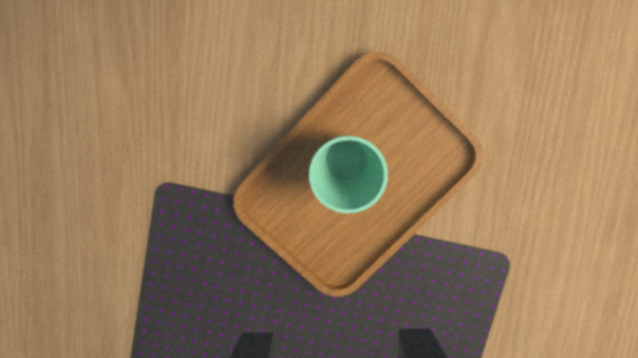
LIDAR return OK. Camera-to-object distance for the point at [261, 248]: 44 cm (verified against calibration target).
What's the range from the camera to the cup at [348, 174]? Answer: Approximately 41.8 cm.
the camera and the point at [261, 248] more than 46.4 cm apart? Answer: No.
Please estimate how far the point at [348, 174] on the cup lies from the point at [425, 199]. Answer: Approximately 6.8 cm.
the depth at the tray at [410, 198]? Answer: Approximately 42.4 cm.
